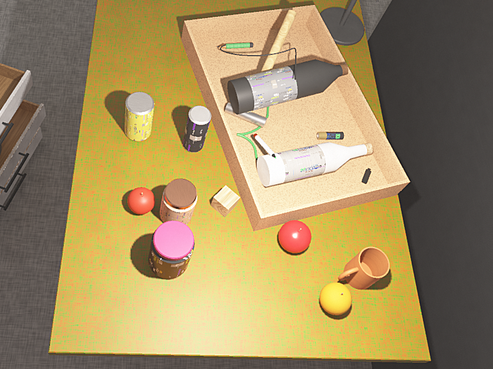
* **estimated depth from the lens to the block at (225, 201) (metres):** 1.23
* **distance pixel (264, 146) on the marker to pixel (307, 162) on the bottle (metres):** 0.11
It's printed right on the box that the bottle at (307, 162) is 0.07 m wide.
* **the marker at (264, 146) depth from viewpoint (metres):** 1.23
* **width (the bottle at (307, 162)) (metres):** 0.07
